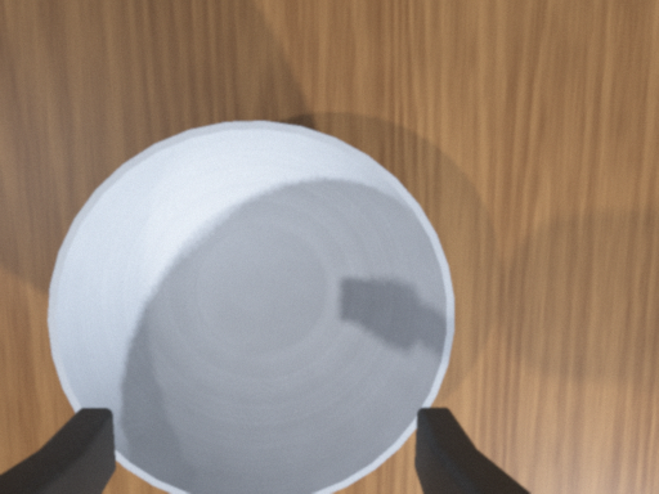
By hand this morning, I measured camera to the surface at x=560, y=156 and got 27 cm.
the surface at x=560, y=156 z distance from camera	27 cm.
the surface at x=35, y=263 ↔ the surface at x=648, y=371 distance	30 cm.
